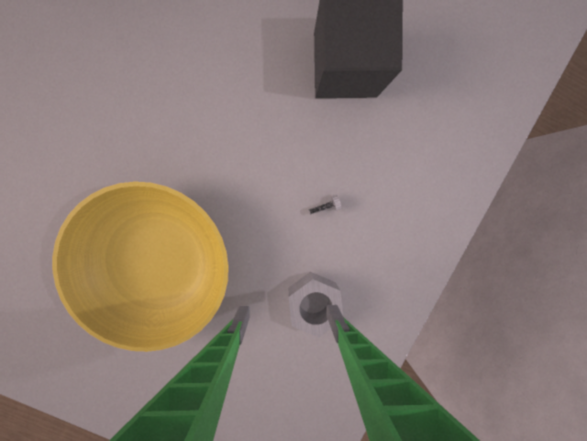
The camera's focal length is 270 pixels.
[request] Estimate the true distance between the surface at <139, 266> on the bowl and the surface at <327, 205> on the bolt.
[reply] approx. 15.2 centimeters
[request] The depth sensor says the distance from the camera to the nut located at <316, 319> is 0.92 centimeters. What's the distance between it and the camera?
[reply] Roughly 20.7 centimeters. The 0.92 centimeters figure must have the wrong number or unit.
